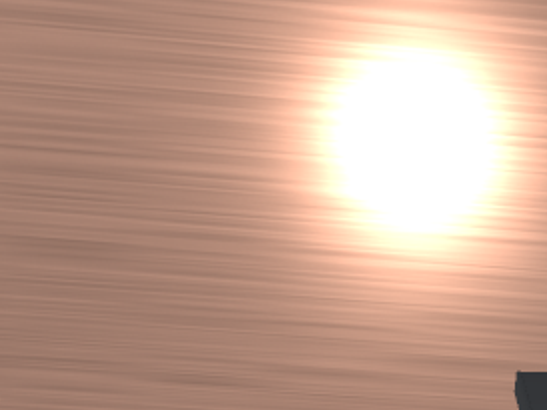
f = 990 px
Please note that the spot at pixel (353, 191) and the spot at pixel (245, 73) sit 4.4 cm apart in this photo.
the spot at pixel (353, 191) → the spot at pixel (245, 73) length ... 4.4 cm
